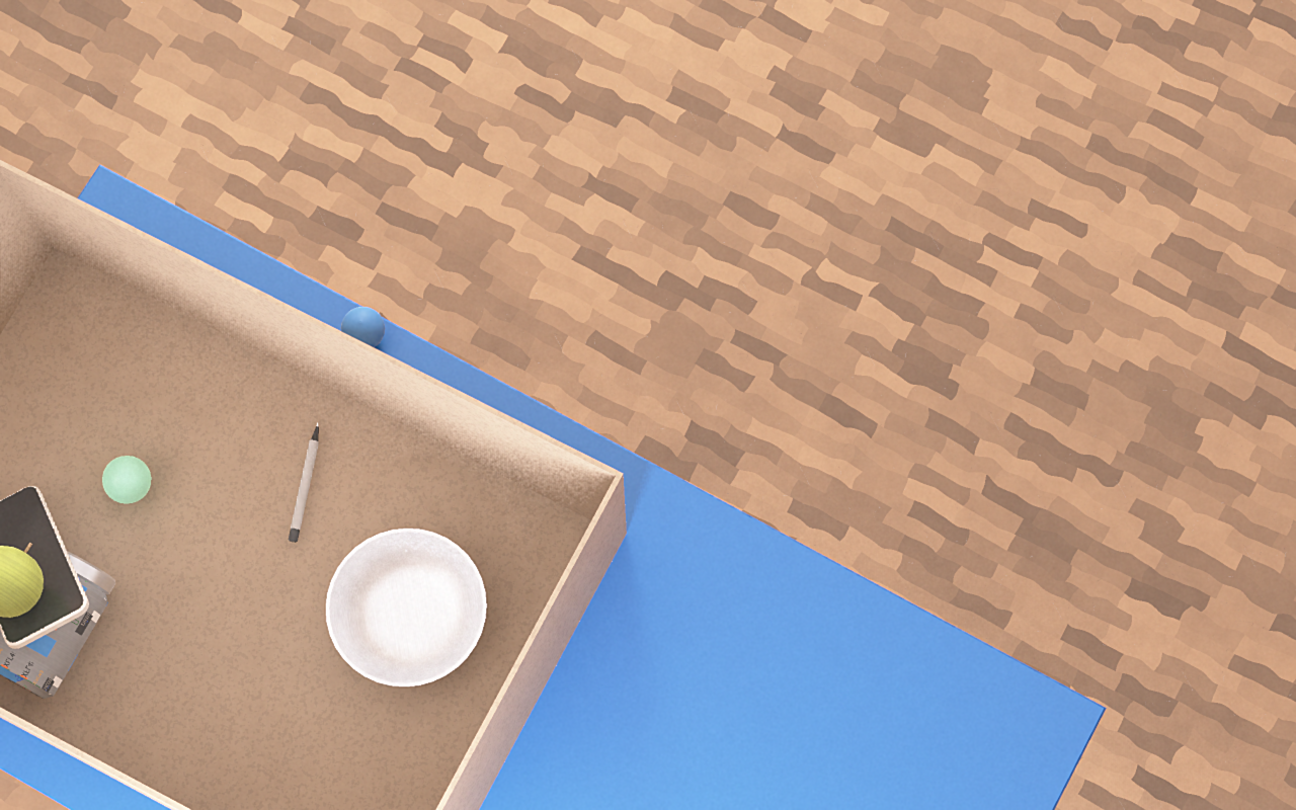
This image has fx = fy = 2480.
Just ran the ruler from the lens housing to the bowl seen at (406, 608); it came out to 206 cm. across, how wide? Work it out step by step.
Depth ≈ 206.0 cm (as stated)
Edges: (326, 607), (485, 607)
Size in the image = 485 − 326 = 159 px
Actual size = depth × size in the image ÷ focal length = 206.0 × 159 ÷ 2480 = 13.2 cm
